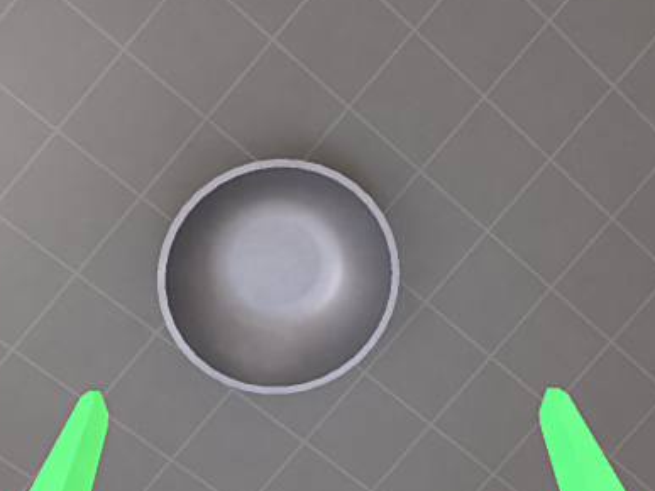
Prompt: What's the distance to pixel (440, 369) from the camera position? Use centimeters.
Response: 31.3

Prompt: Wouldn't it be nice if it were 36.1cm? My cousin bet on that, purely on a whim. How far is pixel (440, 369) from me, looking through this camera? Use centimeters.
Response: 31.3

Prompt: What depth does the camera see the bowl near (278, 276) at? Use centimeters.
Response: 28.3

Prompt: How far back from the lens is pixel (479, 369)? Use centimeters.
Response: 31.6

